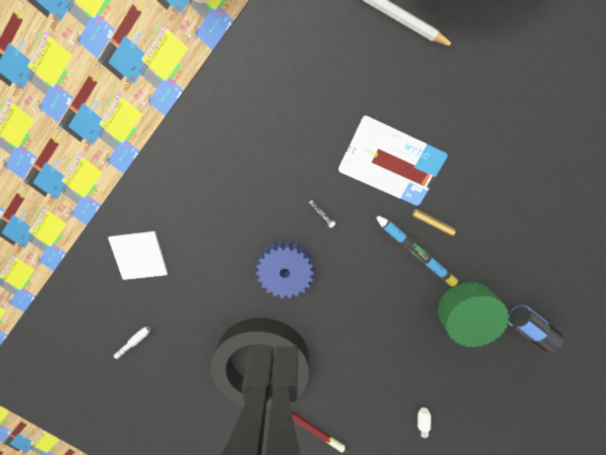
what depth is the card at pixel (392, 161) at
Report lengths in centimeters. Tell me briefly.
Estimated at 31.6 cm.
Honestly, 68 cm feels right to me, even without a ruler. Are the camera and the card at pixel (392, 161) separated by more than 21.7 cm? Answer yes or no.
yes
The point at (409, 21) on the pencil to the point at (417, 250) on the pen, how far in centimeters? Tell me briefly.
That's roughly 19.9 cm.
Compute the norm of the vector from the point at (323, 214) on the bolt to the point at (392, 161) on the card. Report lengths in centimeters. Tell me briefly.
Around 8.1 cm, point to point.
